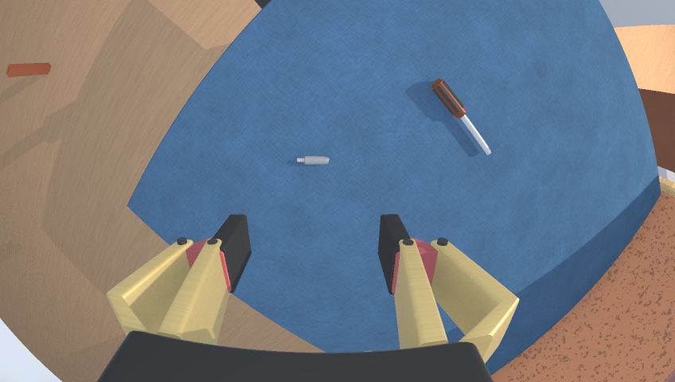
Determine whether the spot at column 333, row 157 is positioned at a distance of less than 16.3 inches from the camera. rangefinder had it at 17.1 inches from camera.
no
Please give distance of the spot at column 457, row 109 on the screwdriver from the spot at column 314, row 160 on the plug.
9 inches
